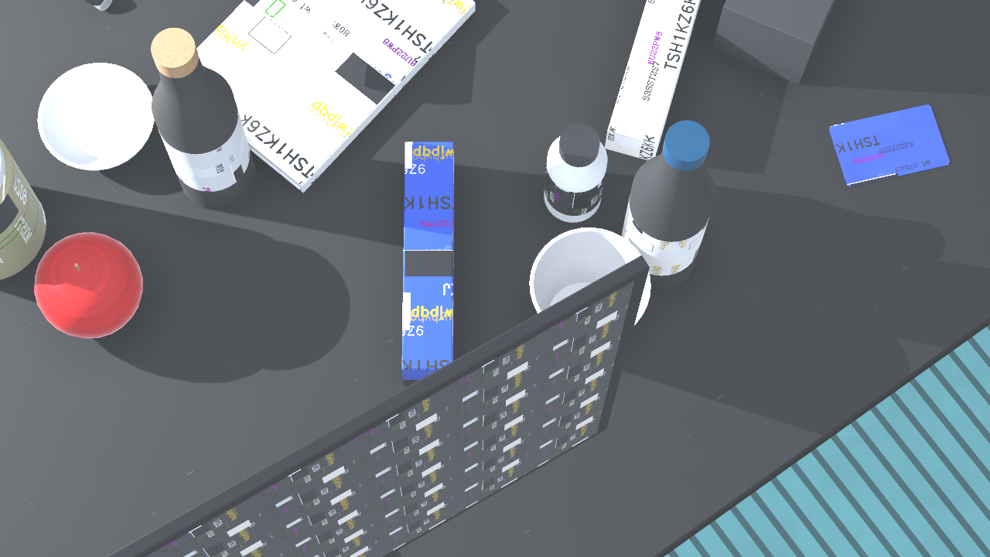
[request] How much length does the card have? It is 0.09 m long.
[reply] 0.09 m
